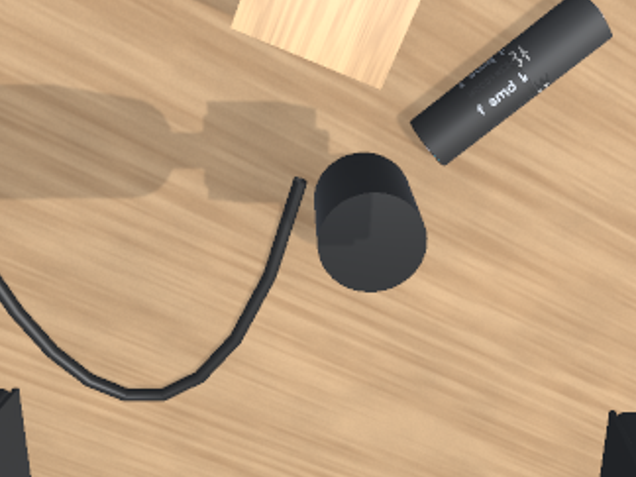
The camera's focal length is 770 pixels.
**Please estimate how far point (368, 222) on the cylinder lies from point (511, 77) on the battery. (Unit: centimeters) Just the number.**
6.2

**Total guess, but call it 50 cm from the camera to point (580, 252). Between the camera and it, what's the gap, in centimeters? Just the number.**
27.3

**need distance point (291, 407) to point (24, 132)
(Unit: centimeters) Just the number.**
13.7

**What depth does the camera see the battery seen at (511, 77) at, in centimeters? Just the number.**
22.6

